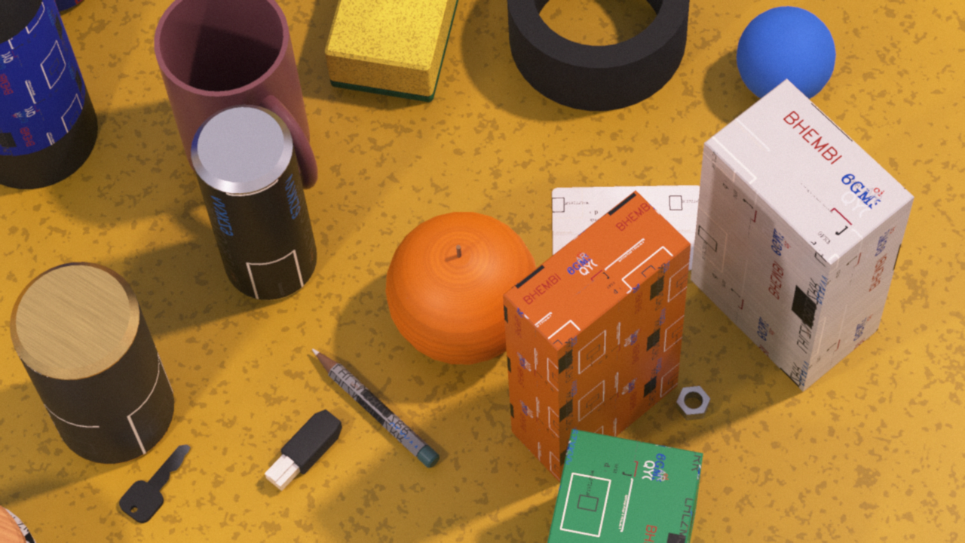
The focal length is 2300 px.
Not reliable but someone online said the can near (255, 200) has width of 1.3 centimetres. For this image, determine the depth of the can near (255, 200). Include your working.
Physical span ≈ 5.2 cm
Endpoints: (208, 214), (303, 190)
Span in pixels = √((303 − 208)² + (214 − 190)²) = 98 px
Depth = focal length × physical span / span in pixels = 2300 × 5.2 / 98 = 122.0 cm
